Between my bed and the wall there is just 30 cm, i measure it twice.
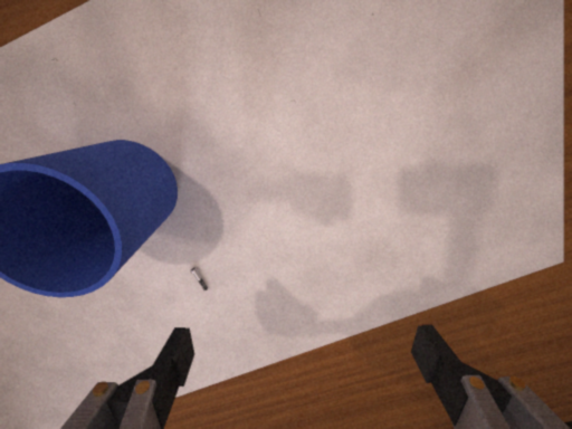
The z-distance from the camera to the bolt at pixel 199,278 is 22 cm.
